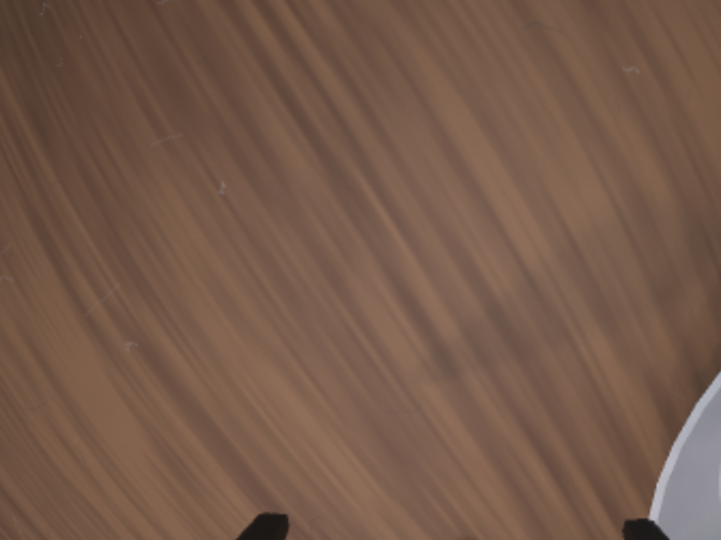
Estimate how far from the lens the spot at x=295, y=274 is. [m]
0.145
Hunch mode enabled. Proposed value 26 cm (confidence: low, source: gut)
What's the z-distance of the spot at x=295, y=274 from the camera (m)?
0.145
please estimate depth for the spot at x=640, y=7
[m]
0.11
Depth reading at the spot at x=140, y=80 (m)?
0.143
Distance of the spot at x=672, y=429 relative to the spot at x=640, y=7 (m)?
0.128
